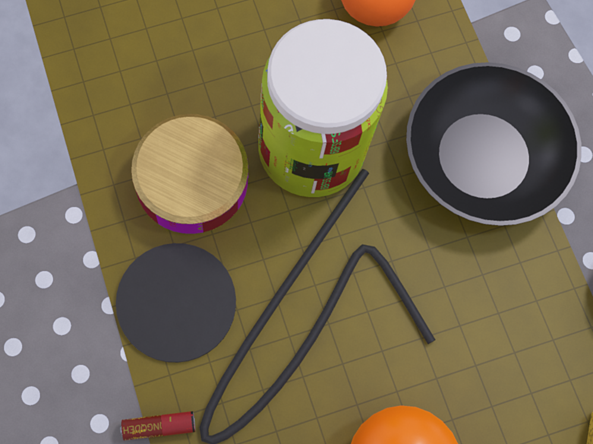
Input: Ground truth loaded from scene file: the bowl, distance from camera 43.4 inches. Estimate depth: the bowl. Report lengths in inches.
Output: 43.4 inches.
